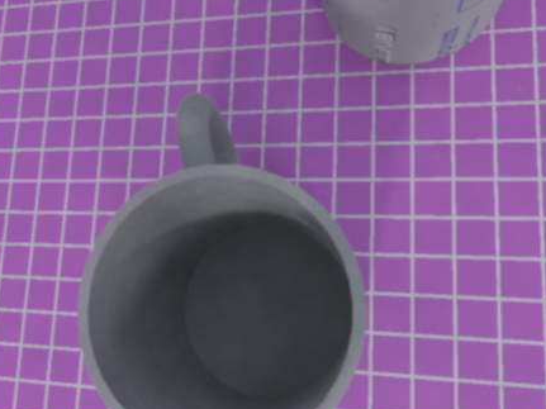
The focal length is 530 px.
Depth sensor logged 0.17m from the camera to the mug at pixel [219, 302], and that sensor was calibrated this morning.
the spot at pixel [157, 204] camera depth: 0.116m.
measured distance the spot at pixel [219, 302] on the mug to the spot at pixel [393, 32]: 0.097m.
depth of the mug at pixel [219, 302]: 0.17m.
